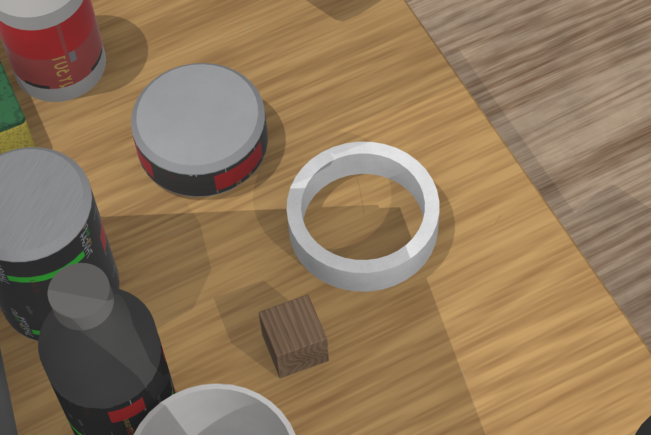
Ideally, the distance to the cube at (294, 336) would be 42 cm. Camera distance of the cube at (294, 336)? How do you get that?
Real size ≈ 3.4 cm
Opposite edges: (266, 346), (321, 326)
Size in pixels = √((321 − 266)² + (346 − 326)²) = 59 px
Focal length ≈ 1500 px
Depth = focal length × real size ÷ size in pixels = 1500 × 3.4 ÷ 59 = 86.4 cm
